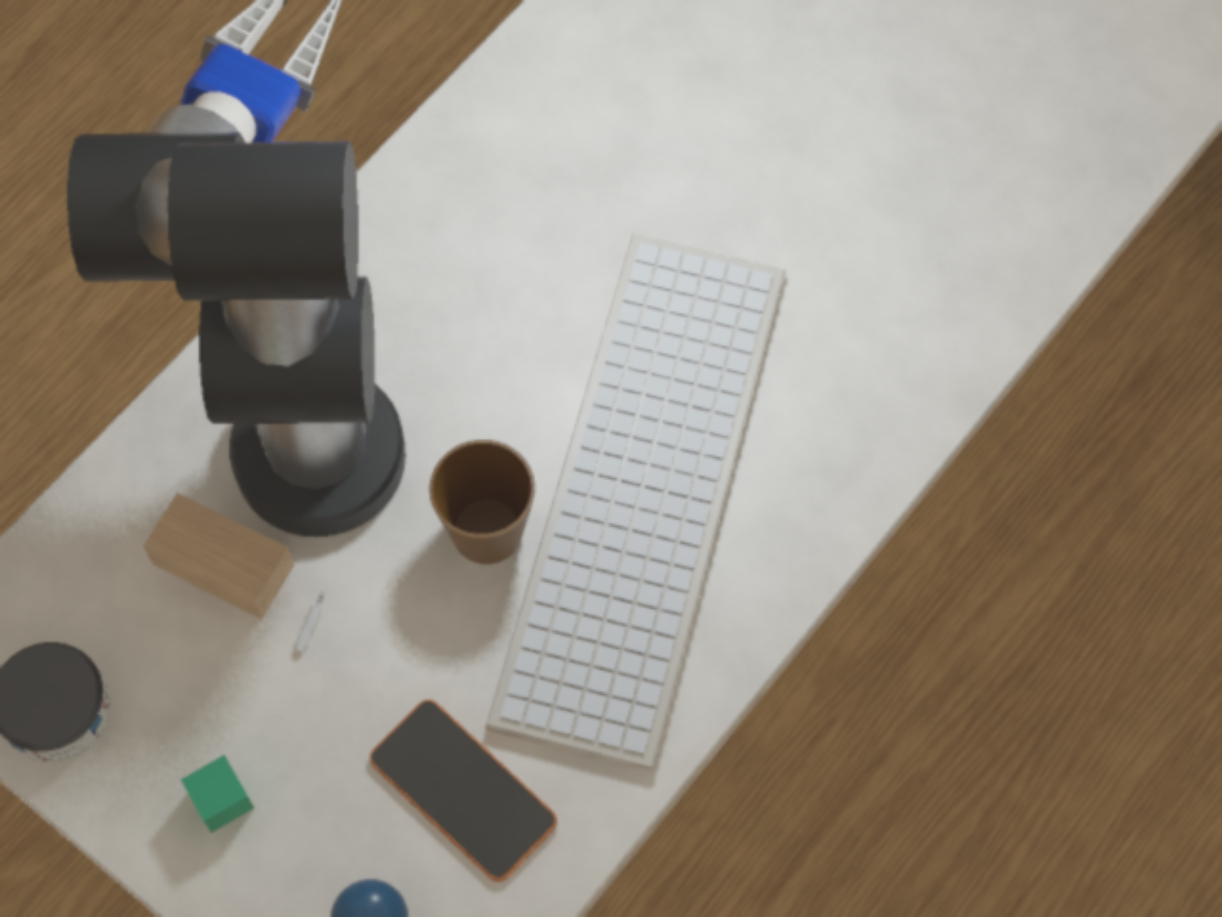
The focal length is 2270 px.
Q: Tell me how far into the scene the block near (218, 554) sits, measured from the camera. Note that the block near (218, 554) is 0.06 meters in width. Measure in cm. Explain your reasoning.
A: Real span ≈ 6.0 cm (as stated)
Endpoints: (203, 587), (235, 522)
Apparent span = √((235 − 203)² + (587 − 522)²) = 72 px
Distance from the camera = focal length × real span / apparent span = 2270 × 6.0 / 72 = 189.2 cm
